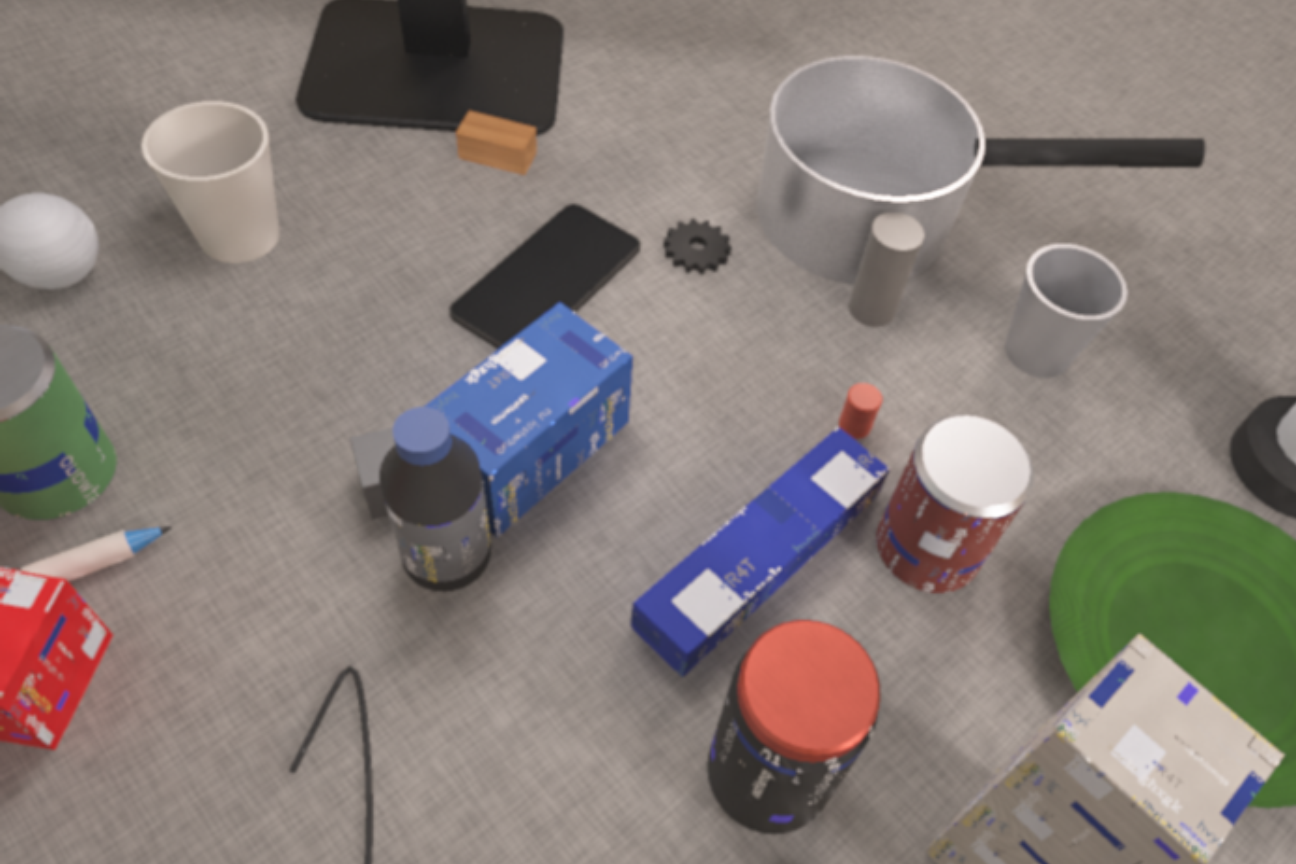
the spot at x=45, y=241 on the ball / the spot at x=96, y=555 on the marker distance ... 23.8 centimeters
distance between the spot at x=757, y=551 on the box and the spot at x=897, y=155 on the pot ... 44.3 centimeters
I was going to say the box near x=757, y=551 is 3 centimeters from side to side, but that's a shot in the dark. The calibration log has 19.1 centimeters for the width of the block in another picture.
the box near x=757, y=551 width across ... 5.3 centimeters
